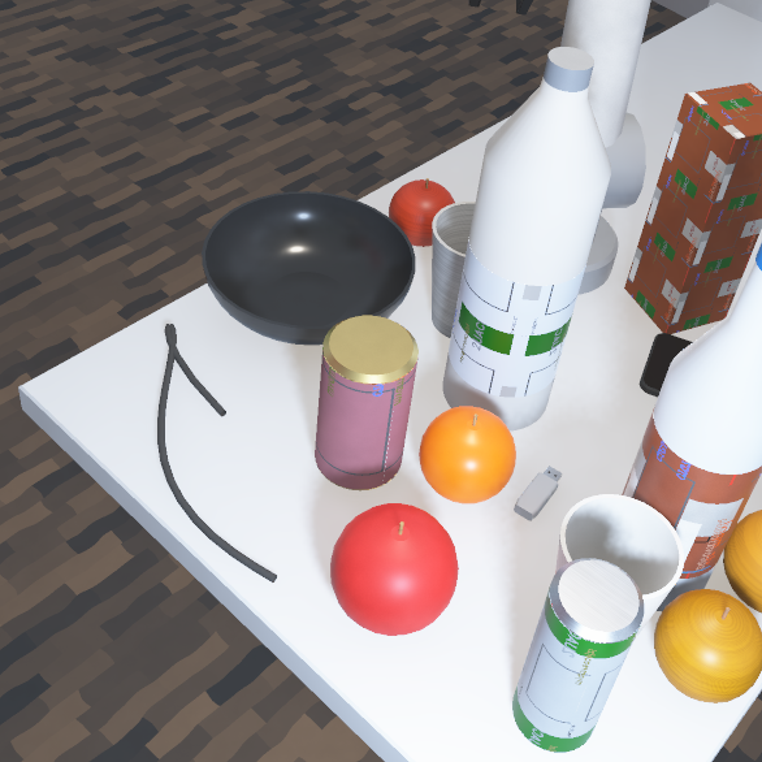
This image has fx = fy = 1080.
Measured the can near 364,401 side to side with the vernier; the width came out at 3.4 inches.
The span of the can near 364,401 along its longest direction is 7 inches.
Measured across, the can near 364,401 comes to 3.4 inches.
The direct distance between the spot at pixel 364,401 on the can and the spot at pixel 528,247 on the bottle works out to 8.2 inches.
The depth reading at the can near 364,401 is 39.3 inches.
